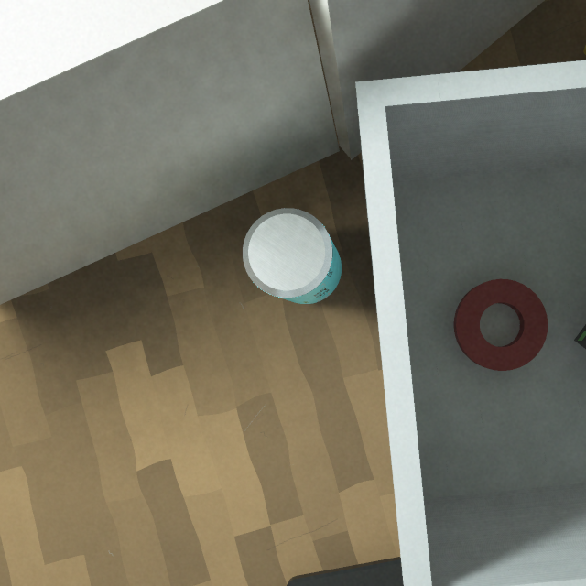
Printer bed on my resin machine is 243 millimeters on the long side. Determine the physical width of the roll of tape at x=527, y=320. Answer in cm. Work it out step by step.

Depth: about 60.0 cm
Edge pixels: (454, 325), (547, 325)
Span in pixels = 547 - 454 = 93 px
Focal length: about 840 px
Physical span = depth * span in pixels / focal length = 60.0 * 93 / 840 = 6.6 cm
